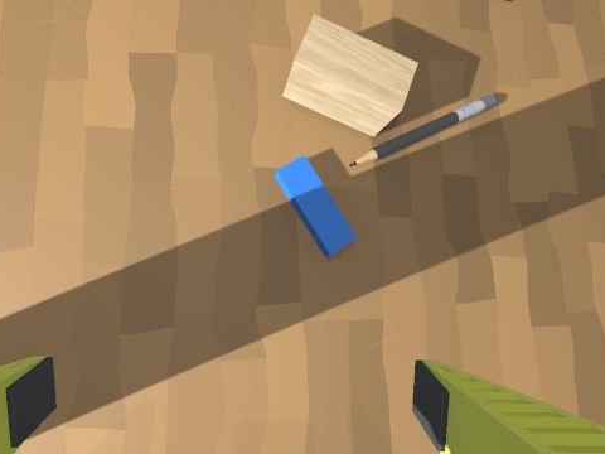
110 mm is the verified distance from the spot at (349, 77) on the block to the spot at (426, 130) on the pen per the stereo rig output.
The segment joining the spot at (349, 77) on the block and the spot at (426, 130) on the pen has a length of 110 mm.
